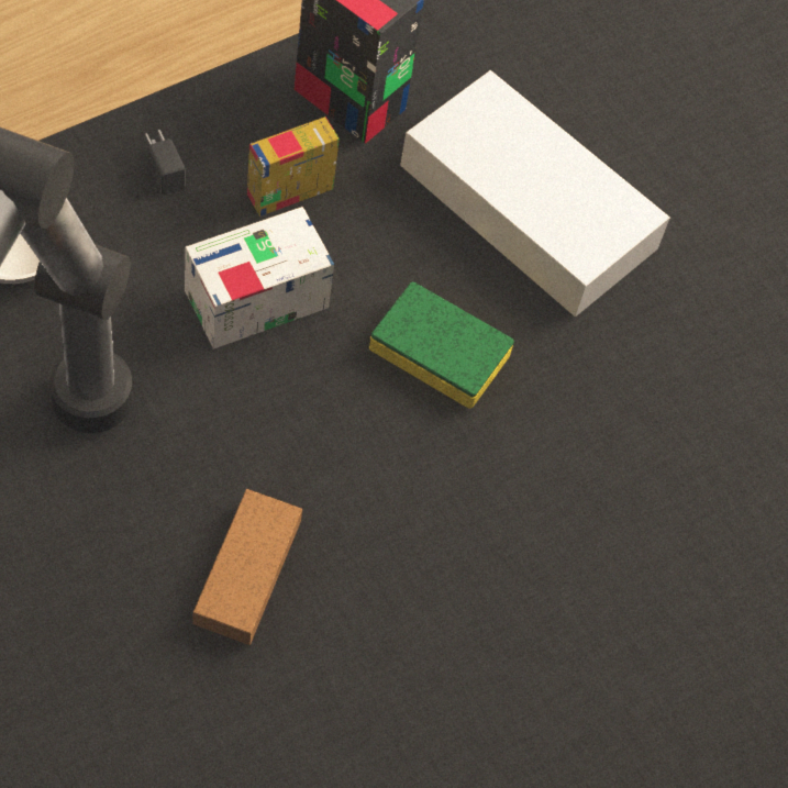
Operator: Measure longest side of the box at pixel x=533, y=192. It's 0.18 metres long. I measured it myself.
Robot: 0.18 metres
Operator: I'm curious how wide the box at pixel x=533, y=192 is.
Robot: about 0.1 metres
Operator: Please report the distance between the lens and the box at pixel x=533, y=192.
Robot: about 1.32 metres
